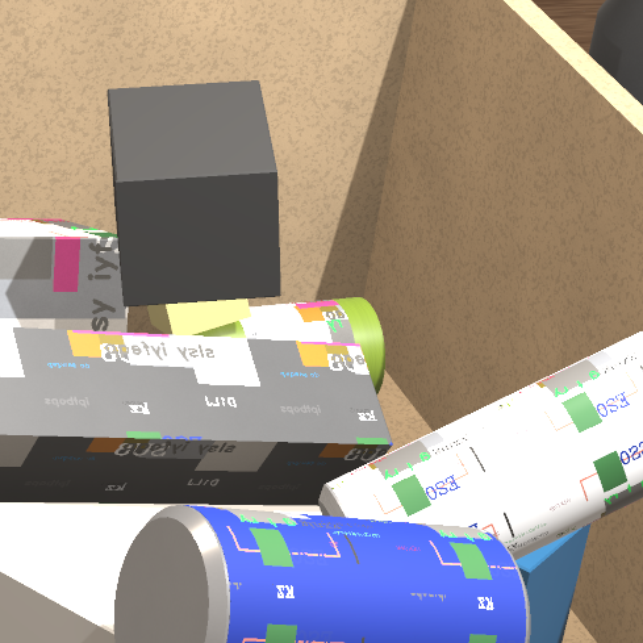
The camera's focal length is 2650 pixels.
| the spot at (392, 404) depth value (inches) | 50 |
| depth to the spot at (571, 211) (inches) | 43.9 |
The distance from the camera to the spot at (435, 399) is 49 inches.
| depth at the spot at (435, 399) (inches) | 49 |
